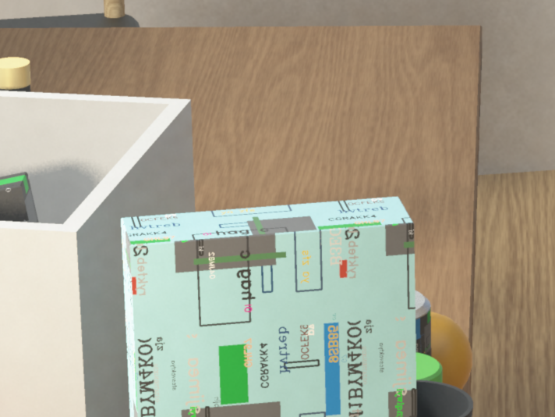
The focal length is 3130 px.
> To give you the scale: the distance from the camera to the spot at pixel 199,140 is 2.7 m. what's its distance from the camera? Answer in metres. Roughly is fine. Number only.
2.7
